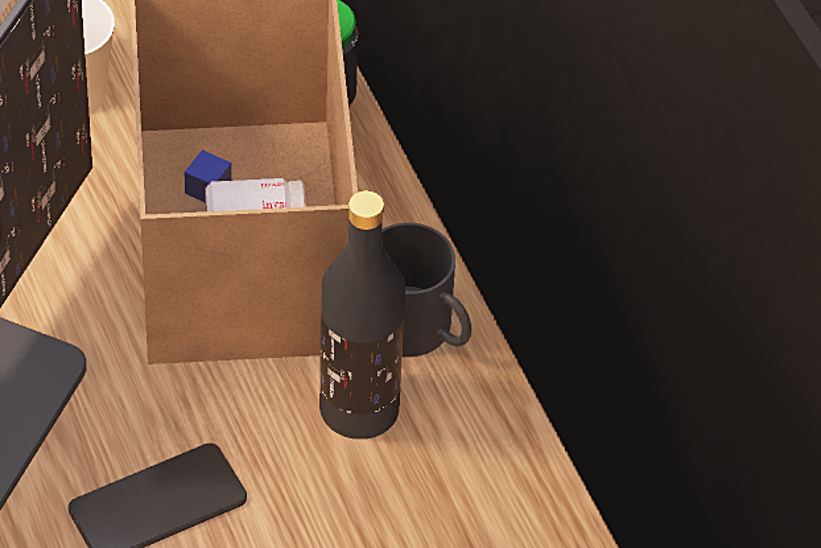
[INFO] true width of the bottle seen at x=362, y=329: 0.07 metres
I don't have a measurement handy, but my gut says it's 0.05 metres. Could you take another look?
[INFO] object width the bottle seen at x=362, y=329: 0.07 metres
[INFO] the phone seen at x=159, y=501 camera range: 2.89 metres
